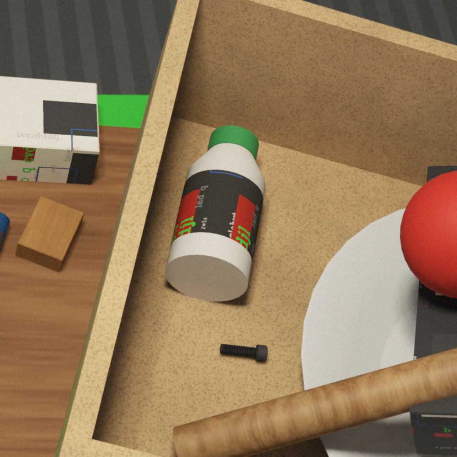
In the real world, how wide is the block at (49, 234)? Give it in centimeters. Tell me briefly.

Looks like 2.8 cm.

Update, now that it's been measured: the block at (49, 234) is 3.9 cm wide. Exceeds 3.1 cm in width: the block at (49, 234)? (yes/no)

Yes.

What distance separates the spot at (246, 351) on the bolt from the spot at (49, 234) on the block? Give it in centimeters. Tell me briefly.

Straight line: 17.9 cm.

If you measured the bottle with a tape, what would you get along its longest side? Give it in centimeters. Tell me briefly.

It's 14.8 cm long.

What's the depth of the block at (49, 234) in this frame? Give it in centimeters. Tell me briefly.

The camera is 99.3 cm from the block at (49, 234).

